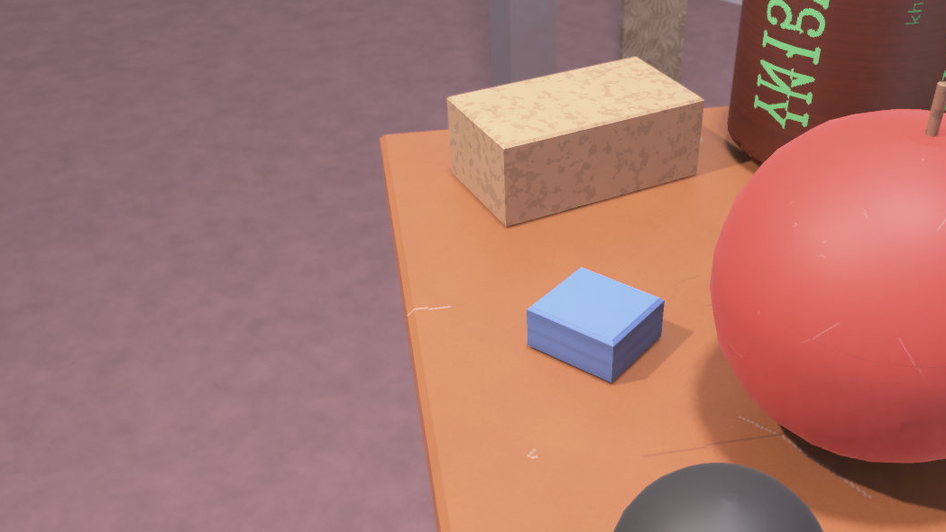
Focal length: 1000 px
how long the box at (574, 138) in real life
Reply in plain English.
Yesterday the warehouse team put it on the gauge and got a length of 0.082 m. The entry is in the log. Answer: The true length of the box at (574, 138), not its pixel size, is 0.082 m.
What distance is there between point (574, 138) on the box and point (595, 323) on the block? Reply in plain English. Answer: The direct distance between point (574, 138) on the box and point (595, 323) on the block works out to 0.079 m.
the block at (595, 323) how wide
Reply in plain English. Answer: The width across the block at (595, 323) works out to 0.03 m.
